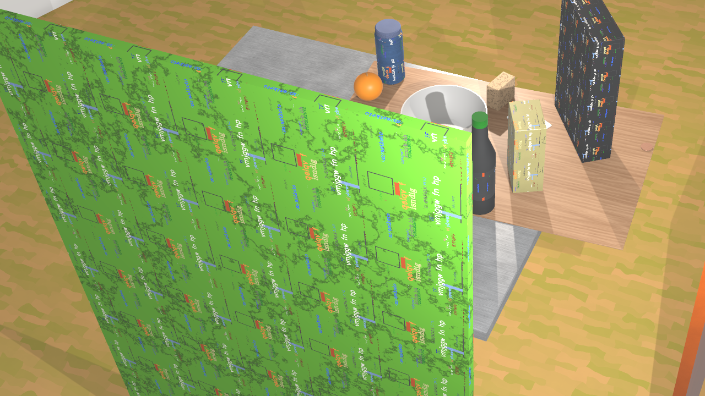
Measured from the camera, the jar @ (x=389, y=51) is 2.2 metres away.
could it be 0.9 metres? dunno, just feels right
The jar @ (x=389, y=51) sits 2.2 metres from the camera.
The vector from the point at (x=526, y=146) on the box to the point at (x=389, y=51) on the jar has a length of 0.4 metres.
